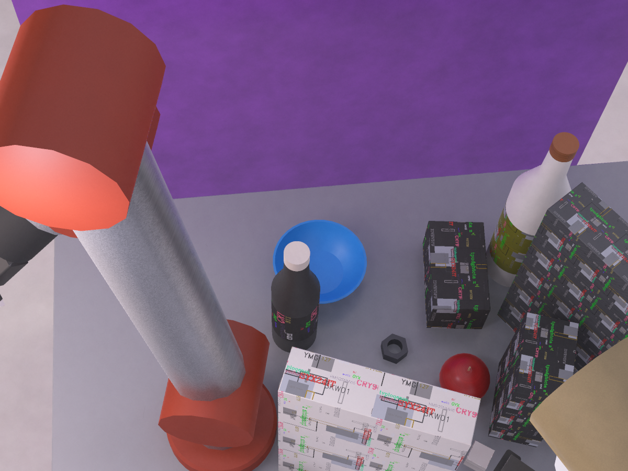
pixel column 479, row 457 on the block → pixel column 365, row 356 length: 19.9 centimetres.
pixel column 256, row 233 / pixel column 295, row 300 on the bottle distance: 24 centimetres.
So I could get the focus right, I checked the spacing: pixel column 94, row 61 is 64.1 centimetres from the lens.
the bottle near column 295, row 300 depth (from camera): 116.8 centimetres.
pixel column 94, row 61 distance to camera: 64.1 centimetres.
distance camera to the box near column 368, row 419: 96.5 centimetres.
